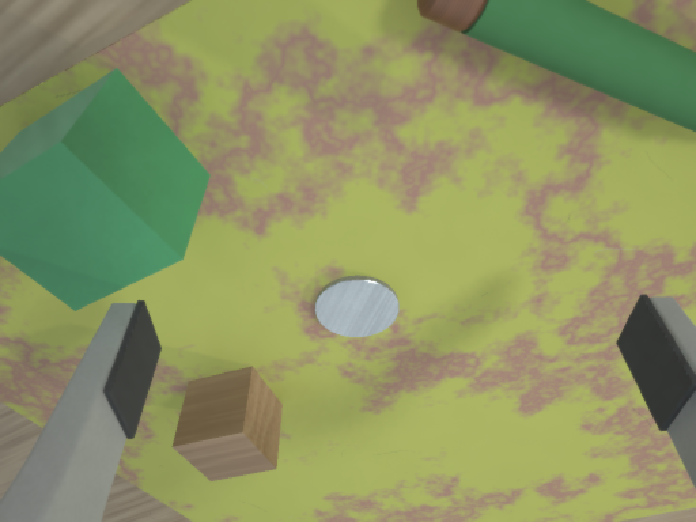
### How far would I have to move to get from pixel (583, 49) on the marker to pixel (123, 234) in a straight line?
roughly 8.7 centimetres

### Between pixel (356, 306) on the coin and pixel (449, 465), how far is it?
roughly 10.3 centimetres

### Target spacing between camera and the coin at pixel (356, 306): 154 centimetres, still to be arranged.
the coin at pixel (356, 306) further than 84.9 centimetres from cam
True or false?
false

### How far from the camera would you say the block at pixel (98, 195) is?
roughly 9.2 centimetres

